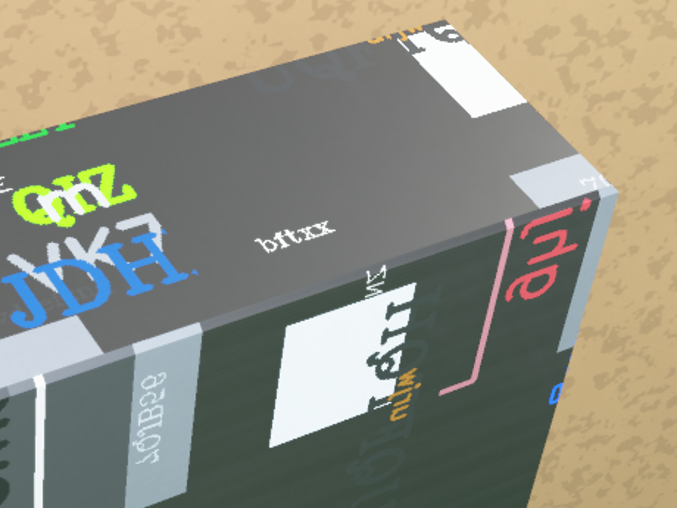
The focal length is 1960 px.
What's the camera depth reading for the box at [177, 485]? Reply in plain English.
227 millimeters.
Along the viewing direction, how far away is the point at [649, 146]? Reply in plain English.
Around 304 millimeters.
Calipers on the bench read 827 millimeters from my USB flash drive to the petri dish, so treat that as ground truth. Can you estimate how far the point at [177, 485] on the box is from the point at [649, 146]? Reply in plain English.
About 111 millimeters apart.
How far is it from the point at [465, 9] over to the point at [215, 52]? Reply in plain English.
Estimated: 36 millimeters.
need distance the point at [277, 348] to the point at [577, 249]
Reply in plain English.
I get 43 millimeters.
